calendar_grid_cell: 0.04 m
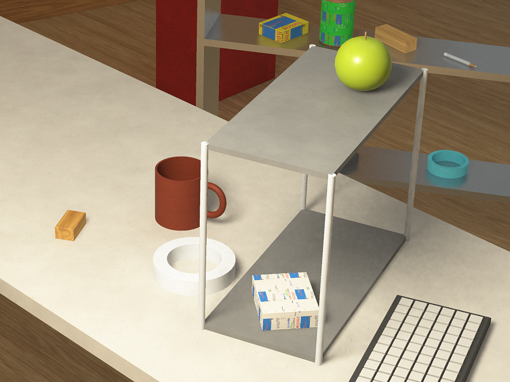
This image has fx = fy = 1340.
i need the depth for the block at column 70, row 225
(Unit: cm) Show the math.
Physical size: about 3.3 cm
Edges: (61, 218), (80, 232)
Size in pixels = sqrt((80 - 61)^2 + (232 - 218)^2) = 24 px
Distance from the camera = focal length * physical size / size in pixels = 1340 * 3.3 / 24 = 184.2 cm
